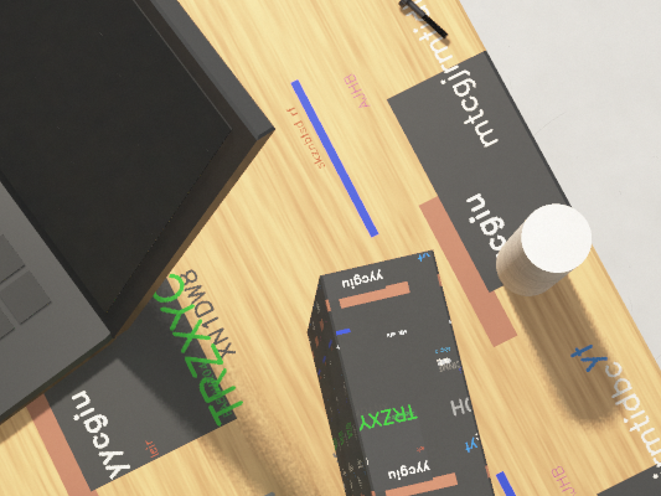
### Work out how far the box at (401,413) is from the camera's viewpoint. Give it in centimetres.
54.3 cm.

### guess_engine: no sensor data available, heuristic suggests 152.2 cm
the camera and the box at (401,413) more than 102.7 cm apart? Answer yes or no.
No.

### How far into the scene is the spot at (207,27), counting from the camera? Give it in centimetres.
74.5 cm.

